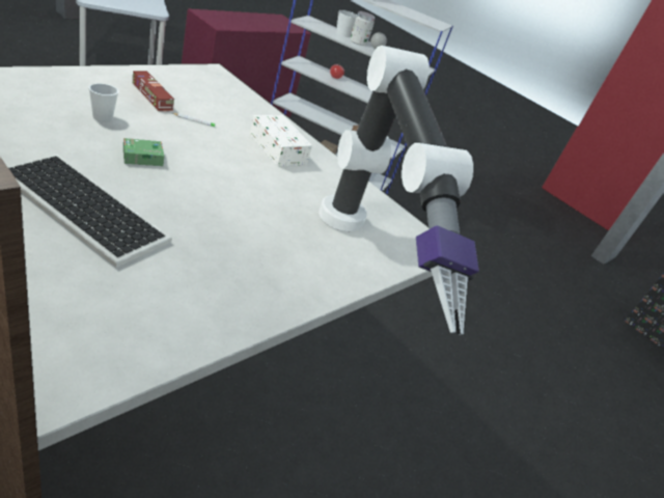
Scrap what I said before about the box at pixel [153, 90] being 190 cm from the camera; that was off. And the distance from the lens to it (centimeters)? About 150 cm.
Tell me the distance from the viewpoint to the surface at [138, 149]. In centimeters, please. Its depth is about 126 cm.
